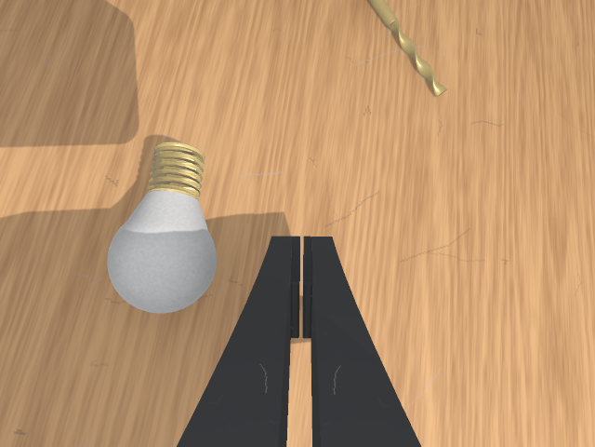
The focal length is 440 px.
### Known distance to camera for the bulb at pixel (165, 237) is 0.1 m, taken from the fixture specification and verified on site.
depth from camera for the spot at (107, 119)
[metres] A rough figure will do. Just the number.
0.13

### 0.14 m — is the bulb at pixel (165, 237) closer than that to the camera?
yes

